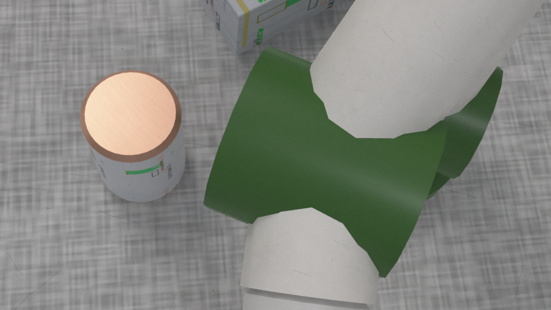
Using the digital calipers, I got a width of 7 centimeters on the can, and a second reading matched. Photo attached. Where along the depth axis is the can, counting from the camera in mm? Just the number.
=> 547
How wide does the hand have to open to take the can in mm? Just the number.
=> 70
